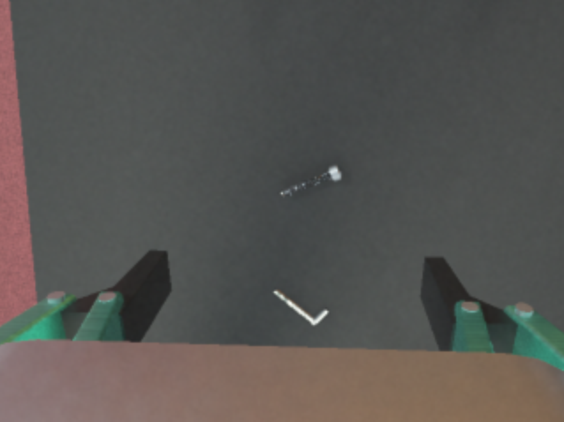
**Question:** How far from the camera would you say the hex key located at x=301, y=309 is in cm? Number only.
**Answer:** 29.3

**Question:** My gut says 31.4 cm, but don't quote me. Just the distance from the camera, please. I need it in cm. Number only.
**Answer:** 29.3

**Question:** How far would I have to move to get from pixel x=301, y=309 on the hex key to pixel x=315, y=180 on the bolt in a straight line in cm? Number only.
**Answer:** 9

